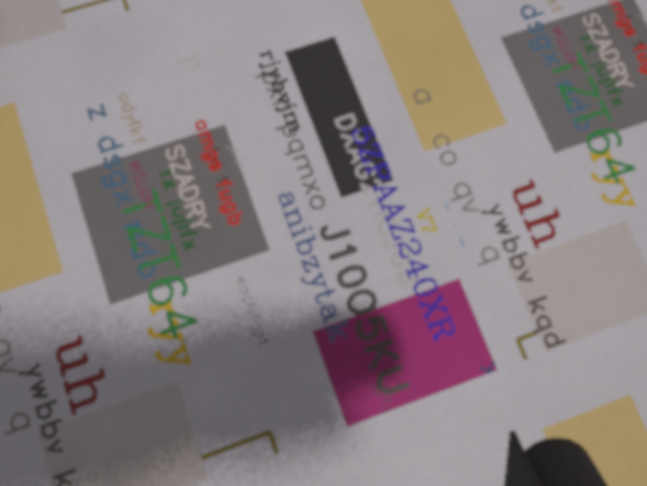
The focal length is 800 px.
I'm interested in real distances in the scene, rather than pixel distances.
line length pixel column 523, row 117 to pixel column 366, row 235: 44 millimeters.
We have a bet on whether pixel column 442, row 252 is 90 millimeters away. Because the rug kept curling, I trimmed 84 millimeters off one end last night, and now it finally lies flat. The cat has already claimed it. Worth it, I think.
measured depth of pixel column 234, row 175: 165 millimeters.
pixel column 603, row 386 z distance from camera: 163 millimeters.
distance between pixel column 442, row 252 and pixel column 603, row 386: 40 millimeters.
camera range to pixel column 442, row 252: 166 millimeters.
